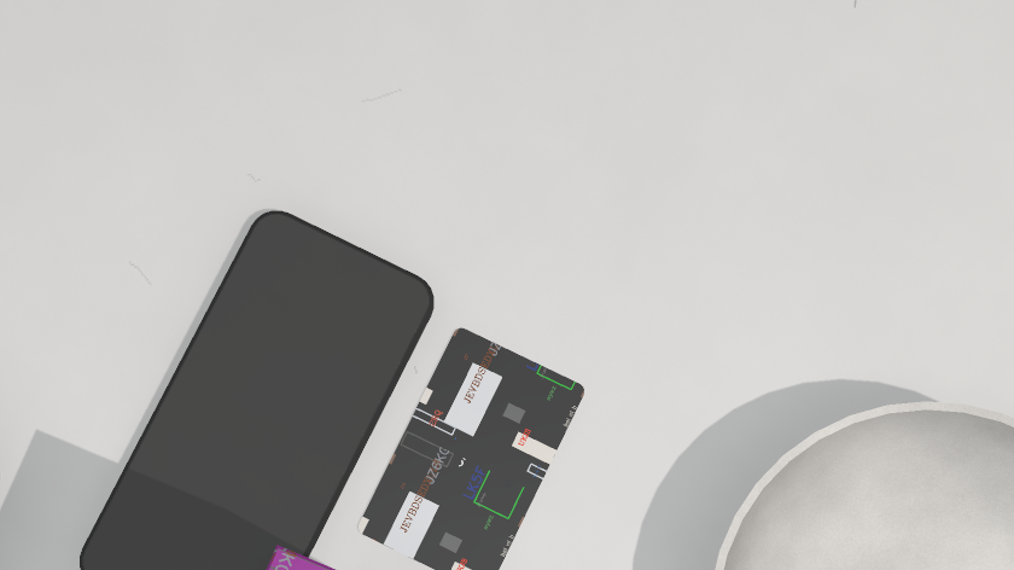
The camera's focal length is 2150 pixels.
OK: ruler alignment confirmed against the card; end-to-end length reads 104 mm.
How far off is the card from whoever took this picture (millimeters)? roughly 976 mm
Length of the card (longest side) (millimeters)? 104 mm
